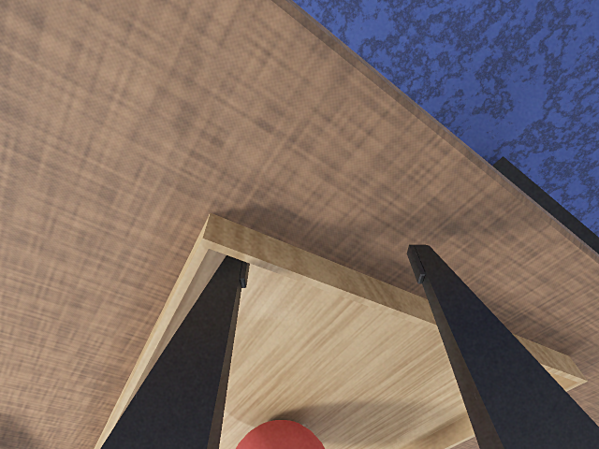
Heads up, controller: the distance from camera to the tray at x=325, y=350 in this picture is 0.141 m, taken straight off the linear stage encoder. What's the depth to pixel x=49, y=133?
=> 0.082 m.
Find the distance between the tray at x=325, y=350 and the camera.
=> 0.141 m.
